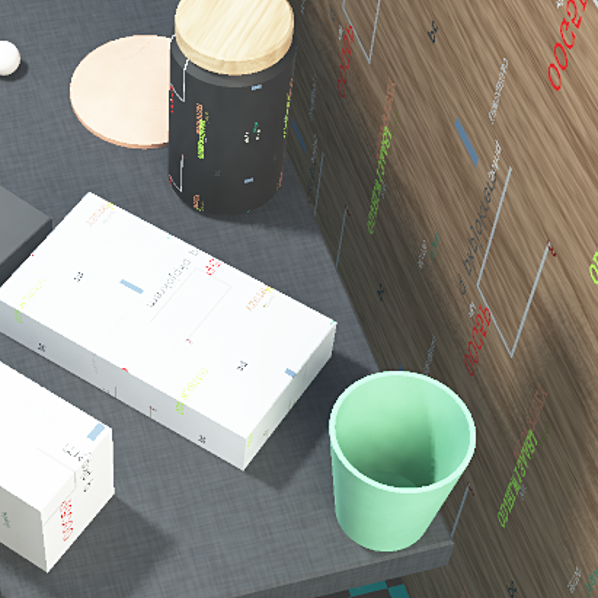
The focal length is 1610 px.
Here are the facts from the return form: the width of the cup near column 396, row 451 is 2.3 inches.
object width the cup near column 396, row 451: 2.3 inches.
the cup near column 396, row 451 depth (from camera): 27.5 inches.
